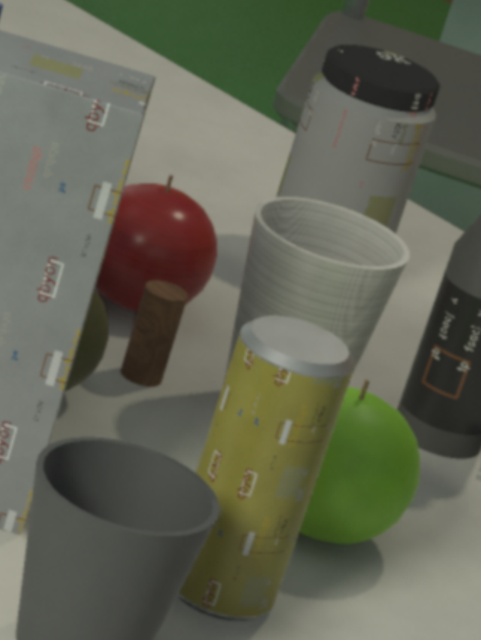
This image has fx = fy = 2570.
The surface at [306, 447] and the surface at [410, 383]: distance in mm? about 277 millimeters
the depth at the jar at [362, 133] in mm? about 1525 millimeters
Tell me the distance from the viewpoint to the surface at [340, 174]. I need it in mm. about 1537 millimeters
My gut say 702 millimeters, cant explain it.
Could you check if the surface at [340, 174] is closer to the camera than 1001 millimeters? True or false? false
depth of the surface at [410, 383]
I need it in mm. about 1408 millimeters
